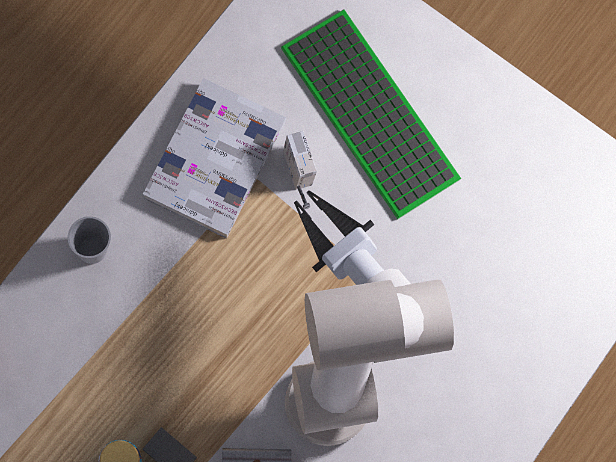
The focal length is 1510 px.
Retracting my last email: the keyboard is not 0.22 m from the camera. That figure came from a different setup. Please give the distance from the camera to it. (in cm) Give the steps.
True span ≈ 13.2 cm
Edges: (339, 134), (401, 92)
Span in pixels = √((401 − 339)² + (134 − 92)²) = 75 px
Distance from the camera = focal length × true span / span in pixels = 1510 × 13.2 / 75 = 265.8 cm
